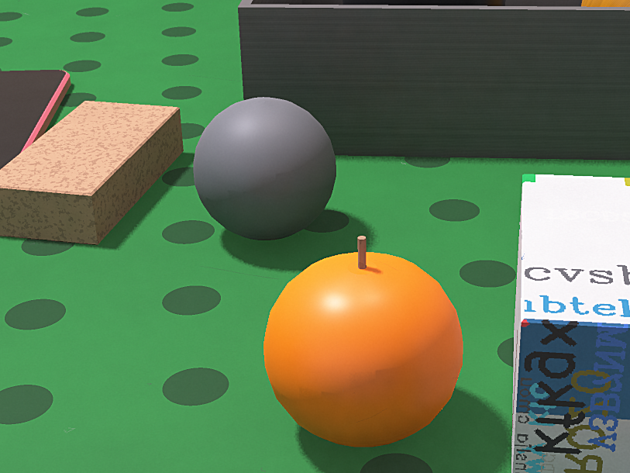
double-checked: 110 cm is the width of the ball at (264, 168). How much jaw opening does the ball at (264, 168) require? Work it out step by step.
110 cm can't be right, so I'll go by the picture.
Depth ≈ 47.0 cm
Endpoints: (214, 118), (314, 218)
Size in the image = √((314 - 214)² + (218 - 118)²) = 141 px
Focal length ≈ 1150 px
Physical size = depth · size in the image / focal length = 47.0 · 141 / 1150 = 5.8 cm
